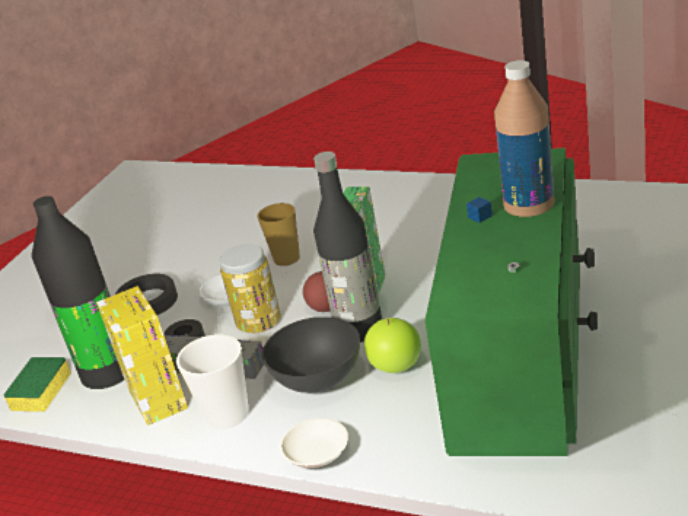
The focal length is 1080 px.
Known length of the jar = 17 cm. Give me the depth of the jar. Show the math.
Actual span ≈ 17.0 cm (as stated)
Edge pixels: (238, 245), (260, 331)
Apparent span = √((260 - 238)² + (331 - 245)²) = 89 px
Depth = focal length · actual span / apparent span = 1080 · 17.0 / 89 = 206.3 cm
